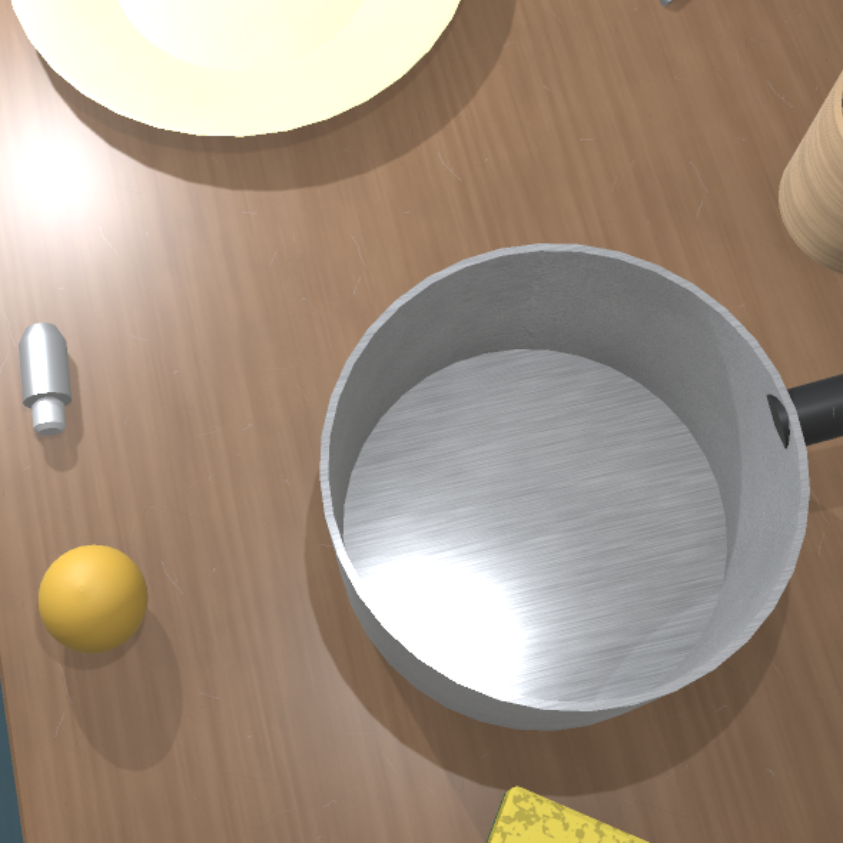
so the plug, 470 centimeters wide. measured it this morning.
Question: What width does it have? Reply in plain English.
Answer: I think there's been a mix-up: it looks like 2 centimeters, not 470 centimeters.

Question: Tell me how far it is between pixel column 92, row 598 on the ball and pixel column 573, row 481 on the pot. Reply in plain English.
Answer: Roughly 20.3 centimeters in a straight line.

